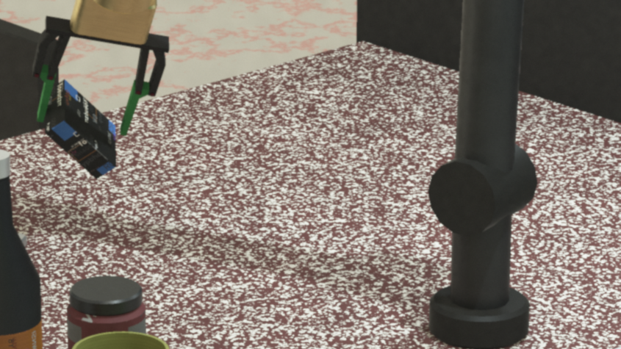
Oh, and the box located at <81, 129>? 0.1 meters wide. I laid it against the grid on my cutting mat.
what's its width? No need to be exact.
0.1 meters
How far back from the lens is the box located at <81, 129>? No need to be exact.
3.3 meters
